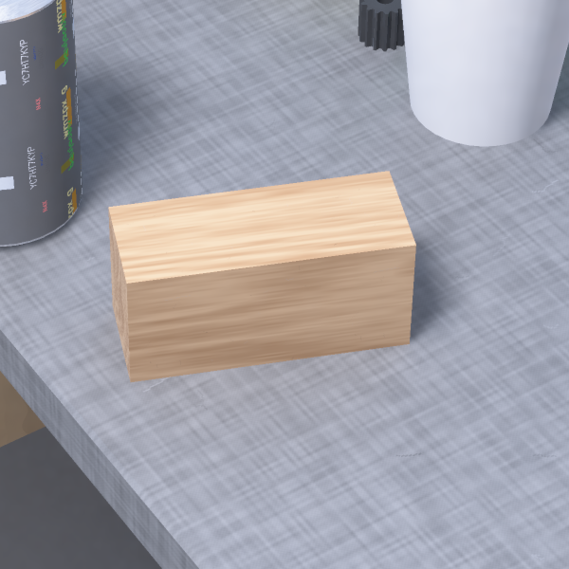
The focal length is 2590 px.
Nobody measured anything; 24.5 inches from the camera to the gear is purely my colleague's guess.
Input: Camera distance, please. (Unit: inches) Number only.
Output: 44.7
